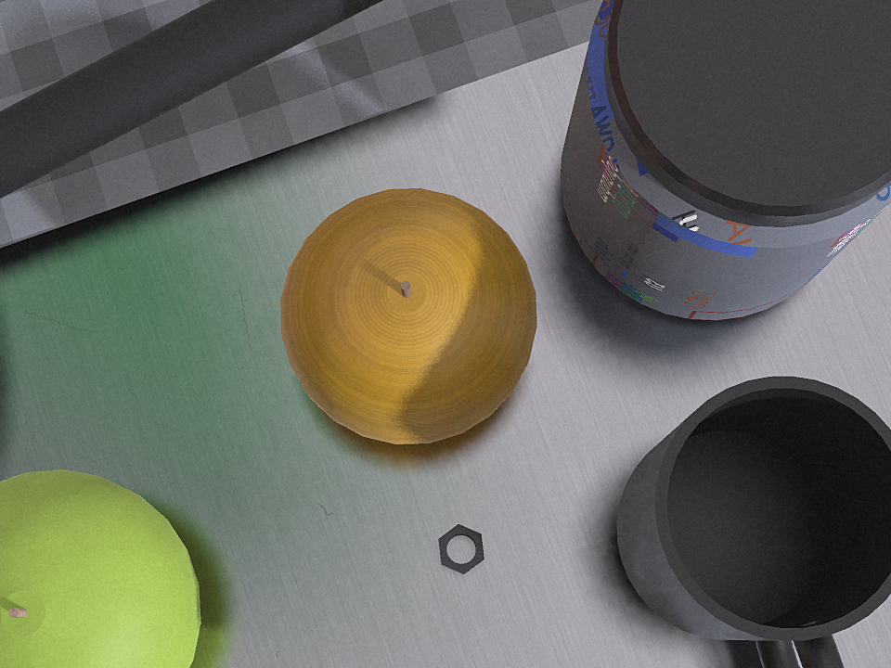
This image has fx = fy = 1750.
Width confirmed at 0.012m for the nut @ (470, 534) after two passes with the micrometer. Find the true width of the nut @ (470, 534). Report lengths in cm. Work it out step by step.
True size = 1.2 cm, as given
So the width is 1.2 cm.
